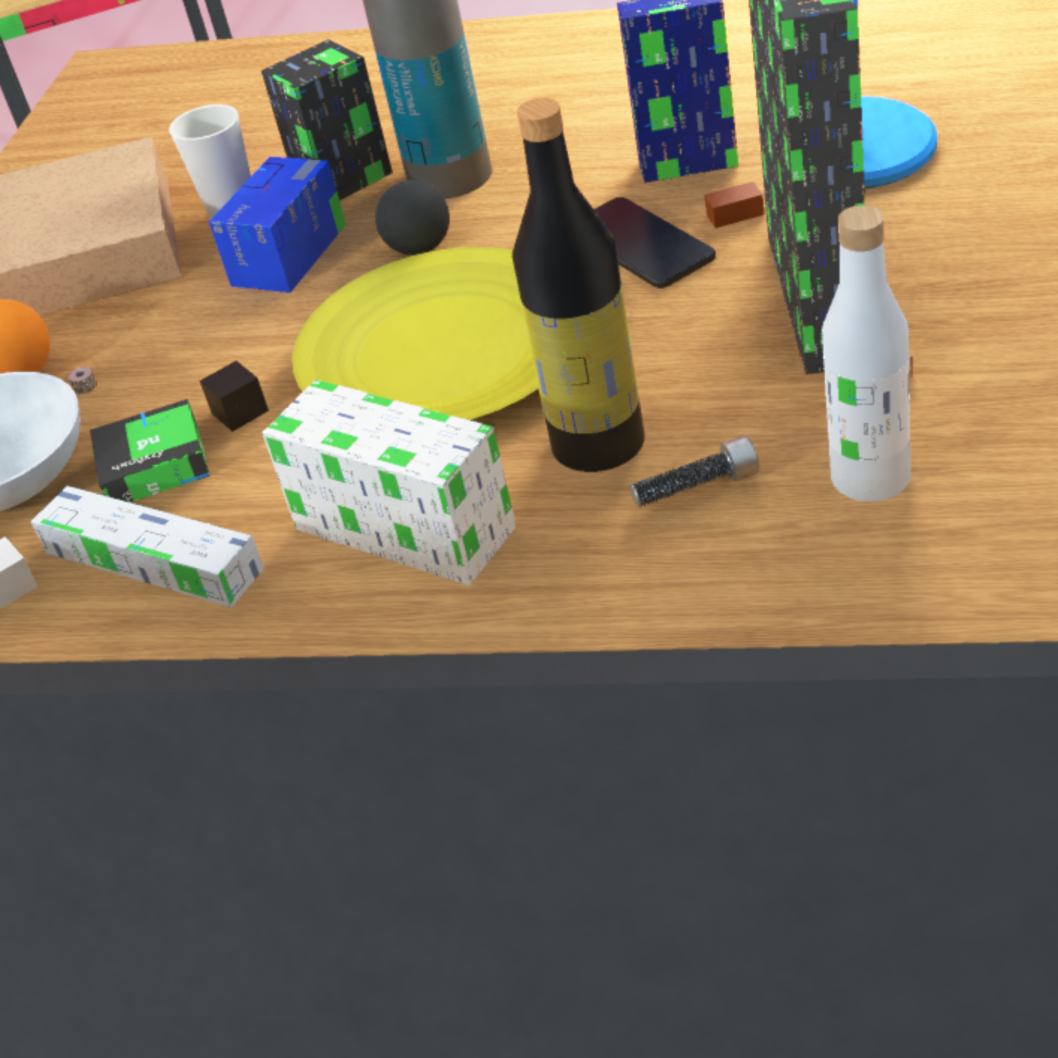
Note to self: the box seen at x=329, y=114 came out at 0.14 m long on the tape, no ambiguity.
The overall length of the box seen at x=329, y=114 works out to 0.14 m.
